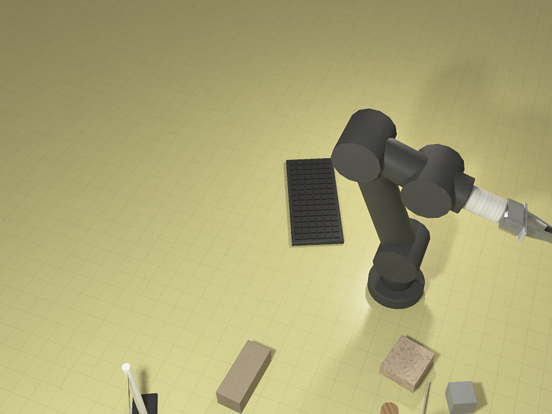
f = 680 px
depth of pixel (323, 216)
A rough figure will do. ~1.7 m
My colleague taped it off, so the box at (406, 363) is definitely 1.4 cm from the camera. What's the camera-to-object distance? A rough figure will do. It looks closer to 1.4 m, so I'd double-check that 1.4 cm.
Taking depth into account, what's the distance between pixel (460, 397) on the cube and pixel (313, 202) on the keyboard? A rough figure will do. ~0.6 m
